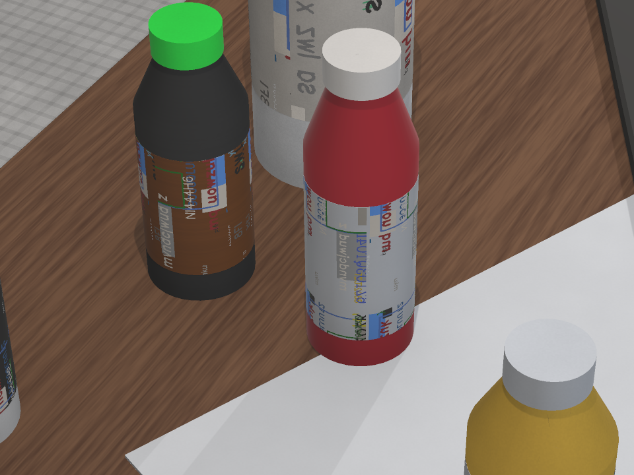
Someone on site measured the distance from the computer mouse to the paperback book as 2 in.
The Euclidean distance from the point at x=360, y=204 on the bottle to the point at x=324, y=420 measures 4 in.
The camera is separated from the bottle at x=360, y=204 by 29 in.
